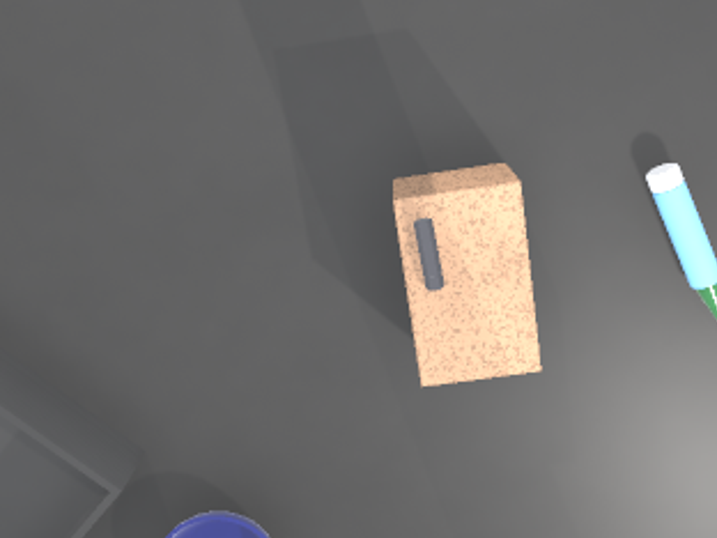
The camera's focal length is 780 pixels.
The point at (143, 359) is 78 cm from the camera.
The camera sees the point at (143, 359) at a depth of 78 cm.
